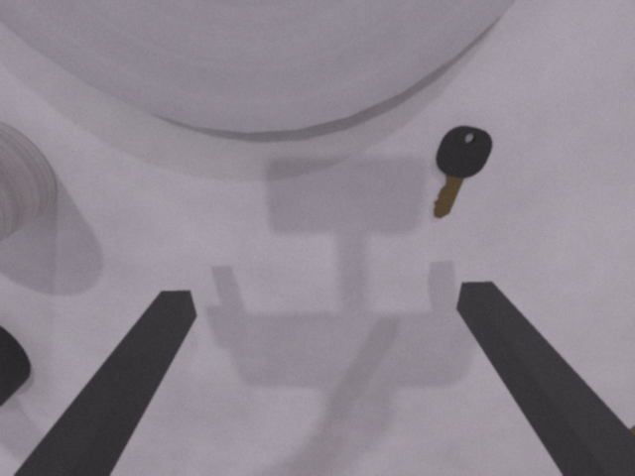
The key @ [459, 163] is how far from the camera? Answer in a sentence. Its depth is about 12.3 centimeters.
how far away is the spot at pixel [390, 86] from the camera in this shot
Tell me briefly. Somewhere near 9.7 centimeters.
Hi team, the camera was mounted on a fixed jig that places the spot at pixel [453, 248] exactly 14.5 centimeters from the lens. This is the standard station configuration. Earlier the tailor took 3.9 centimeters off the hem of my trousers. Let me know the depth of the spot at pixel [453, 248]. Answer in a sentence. It's 14.5 centimeters, as stated.
